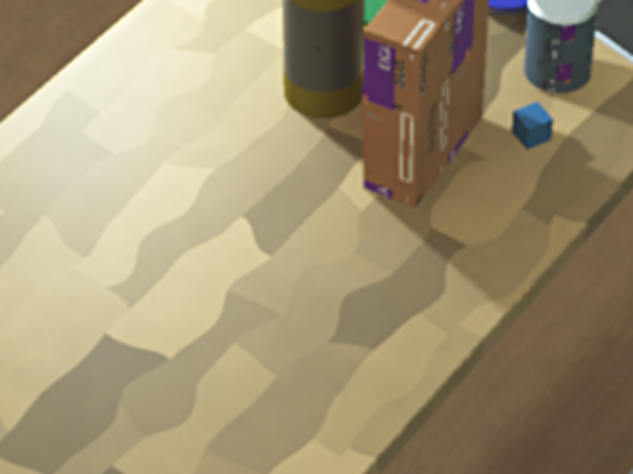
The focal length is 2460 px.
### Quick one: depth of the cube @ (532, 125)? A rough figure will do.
2.6m

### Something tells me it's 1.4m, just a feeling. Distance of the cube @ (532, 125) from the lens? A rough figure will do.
2.6m

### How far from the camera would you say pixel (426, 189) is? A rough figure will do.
2.6m

